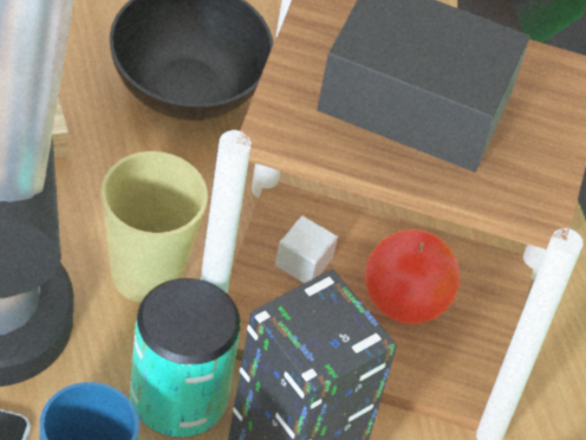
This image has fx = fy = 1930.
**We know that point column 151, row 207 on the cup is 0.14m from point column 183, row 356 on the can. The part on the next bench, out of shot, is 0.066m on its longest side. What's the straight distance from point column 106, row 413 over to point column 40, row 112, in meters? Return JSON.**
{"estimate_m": 0.19}

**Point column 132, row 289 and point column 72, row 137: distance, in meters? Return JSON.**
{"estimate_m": 0.13}

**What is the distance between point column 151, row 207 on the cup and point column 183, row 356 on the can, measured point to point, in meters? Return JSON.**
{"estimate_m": 0.14}

